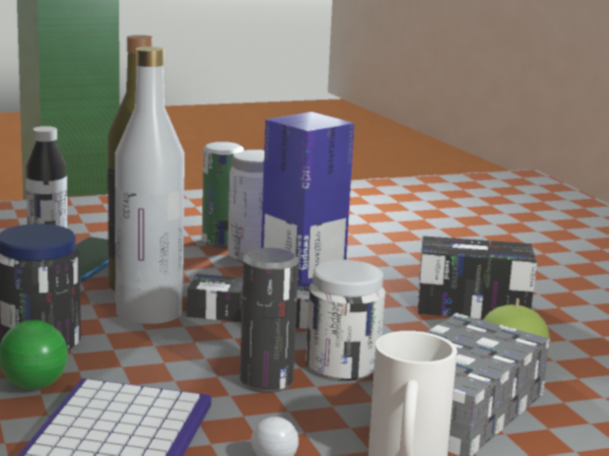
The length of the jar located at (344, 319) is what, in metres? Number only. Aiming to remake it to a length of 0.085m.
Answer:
0.12
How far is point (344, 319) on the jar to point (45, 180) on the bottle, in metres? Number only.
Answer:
0.52
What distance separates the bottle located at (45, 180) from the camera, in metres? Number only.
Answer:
1.478
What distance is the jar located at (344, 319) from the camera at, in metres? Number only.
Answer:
1.111
